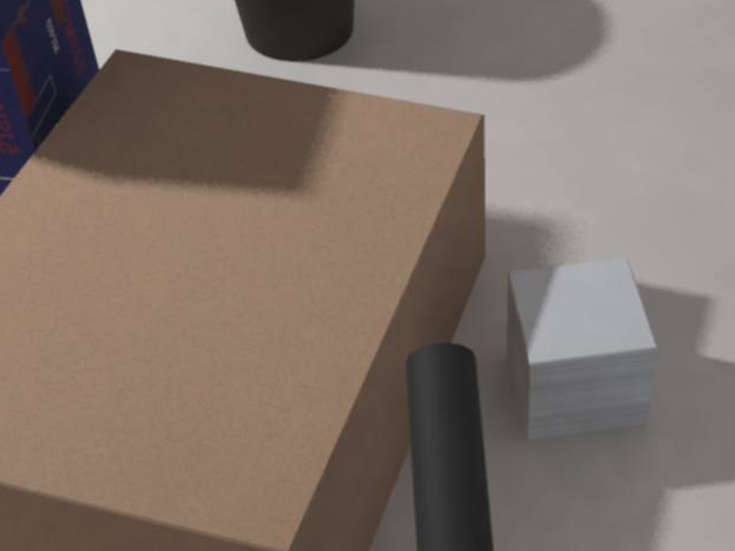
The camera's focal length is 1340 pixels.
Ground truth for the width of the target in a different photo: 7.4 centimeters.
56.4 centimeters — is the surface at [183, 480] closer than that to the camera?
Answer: Yes.
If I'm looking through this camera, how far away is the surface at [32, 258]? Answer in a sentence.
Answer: It's roughly 50.5 centimeters from the lens.
